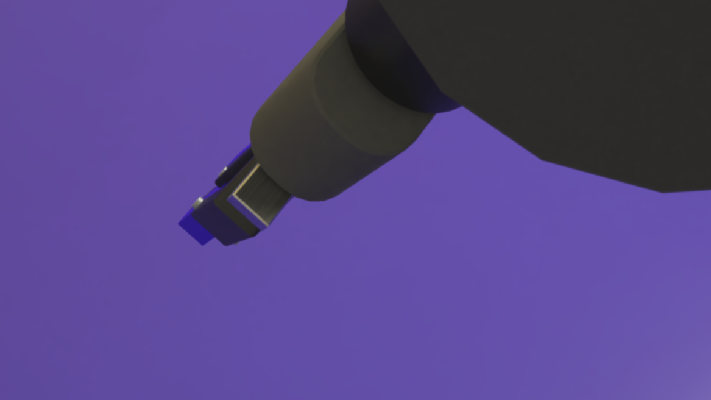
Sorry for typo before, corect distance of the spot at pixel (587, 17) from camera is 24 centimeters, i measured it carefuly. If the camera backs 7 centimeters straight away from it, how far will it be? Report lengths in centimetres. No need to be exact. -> 31 centimeters
